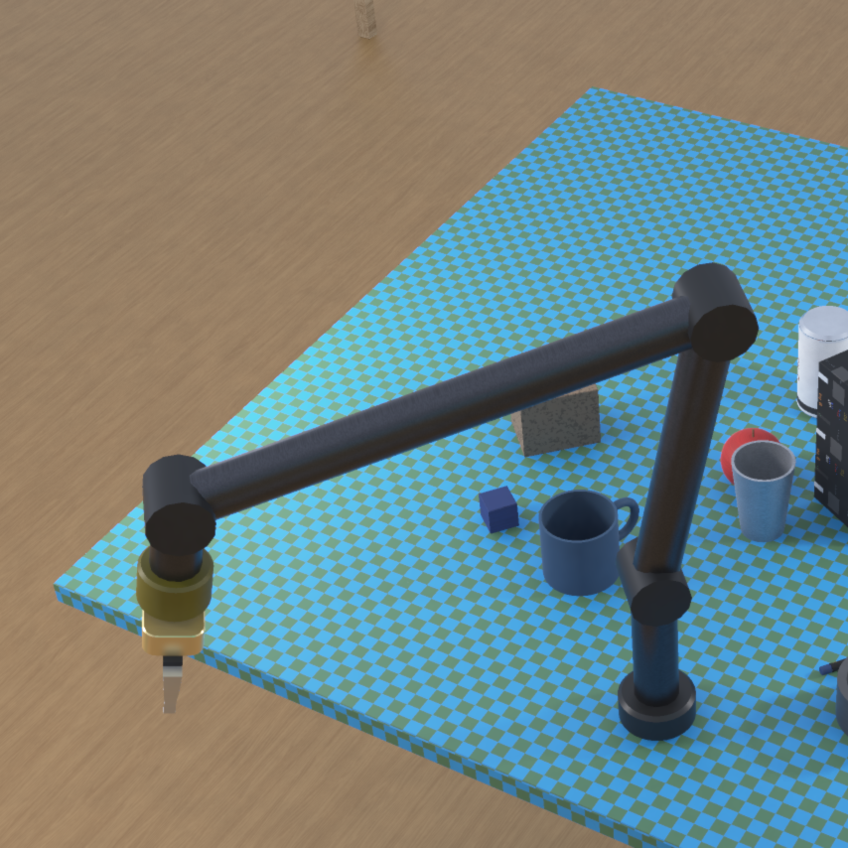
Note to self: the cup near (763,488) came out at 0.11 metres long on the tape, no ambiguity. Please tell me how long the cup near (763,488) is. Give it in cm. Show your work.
Real size ≈ 11.0 cm (your figure)
There's nothing to calculate: the length is 11.0 cm.
